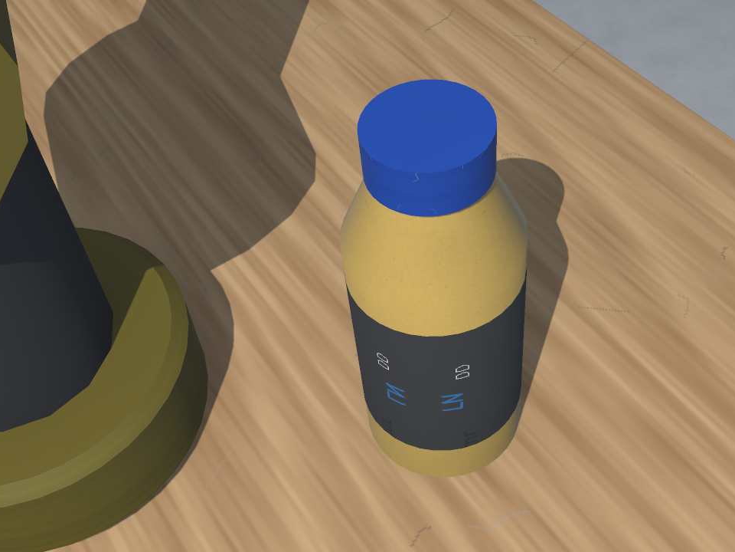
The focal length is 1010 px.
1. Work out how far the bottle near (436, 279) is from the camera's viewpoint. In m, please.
0.226 m
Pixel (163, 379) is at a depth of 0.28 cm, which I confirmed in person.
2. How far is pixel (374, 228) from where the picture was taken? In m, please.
0.227 m
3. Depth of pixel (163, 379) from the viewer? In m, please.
About 0.278 m, going by the photo. Is 0.28 cm a typo?
